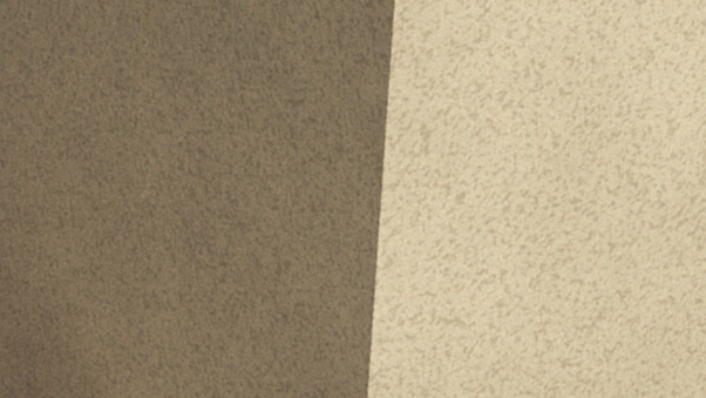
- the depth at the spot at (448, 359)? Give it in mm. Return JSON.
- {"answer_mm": 541}
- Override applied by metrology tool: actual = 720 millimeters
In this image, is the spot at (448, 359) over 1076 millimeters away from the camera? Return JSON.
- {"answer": false}
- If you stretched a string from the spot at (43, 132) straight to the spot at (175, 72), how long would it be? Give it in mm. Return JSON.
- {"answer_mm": 69}
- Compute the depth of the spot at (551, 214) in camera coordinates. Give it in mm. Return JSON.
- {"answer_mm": 711}
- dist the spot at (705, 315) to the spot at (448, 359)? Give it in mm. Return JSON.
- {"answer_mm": 58}
